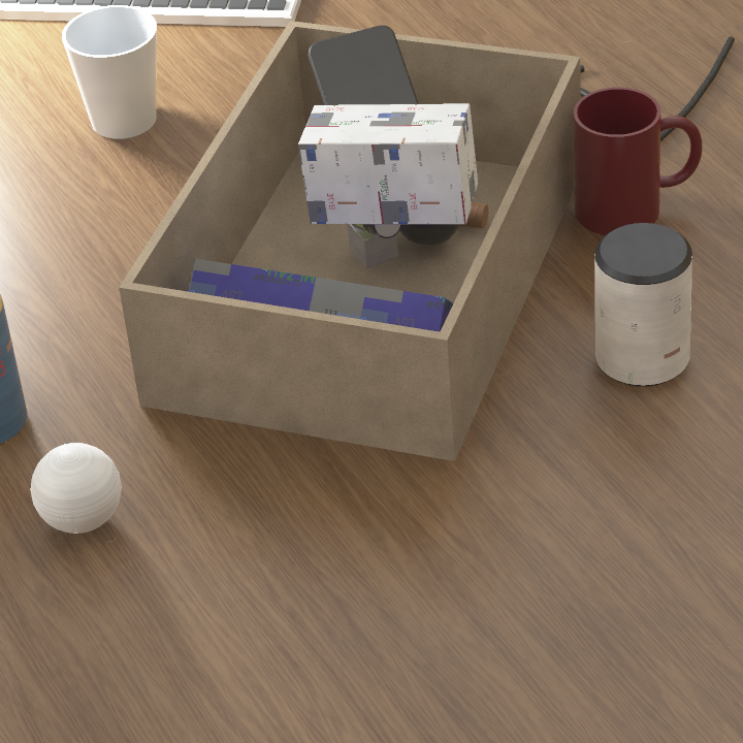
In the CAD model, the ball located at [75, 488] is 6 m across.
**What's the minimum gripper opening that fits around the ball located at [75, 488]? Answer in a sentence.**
It looks closer to 6 centimeters, so I'd double-check that 6 m.

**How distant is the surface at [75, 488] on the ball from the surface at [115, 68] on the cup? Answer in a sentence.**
That's roughly 51 centimeters.

